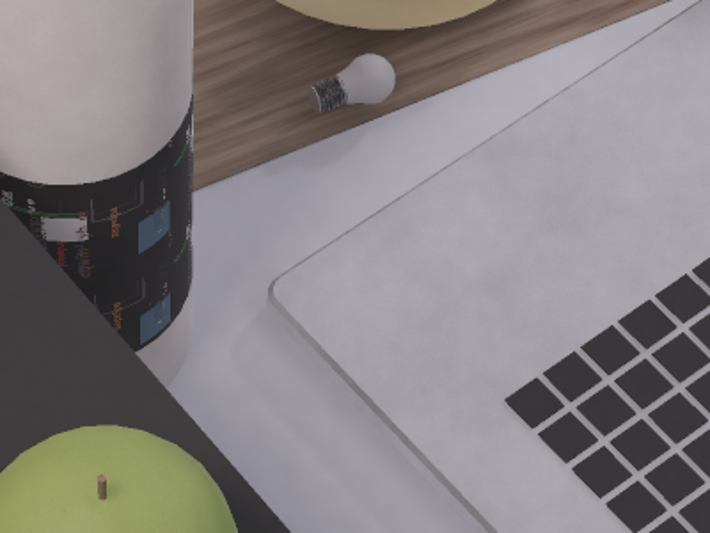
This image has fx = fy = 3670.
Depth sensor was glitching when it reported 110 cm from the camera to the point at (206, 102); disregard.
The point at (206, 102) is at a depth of 146 cm.
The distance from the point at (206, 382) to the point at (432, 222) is 11 cm.
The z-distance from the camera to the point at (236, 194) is 143 cm.
